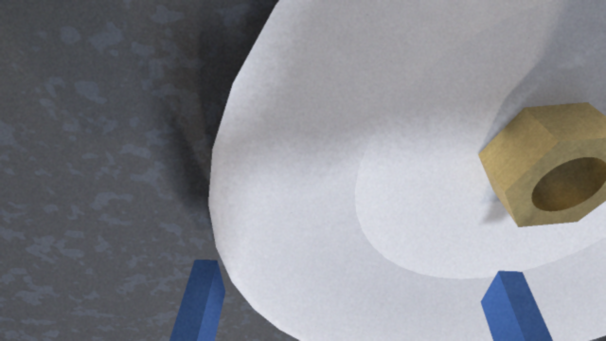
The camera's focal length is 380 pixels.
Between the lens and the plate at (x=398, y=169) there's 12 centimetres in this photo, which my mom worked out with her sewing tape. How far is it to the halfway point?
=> It works out to 6 centimetres.
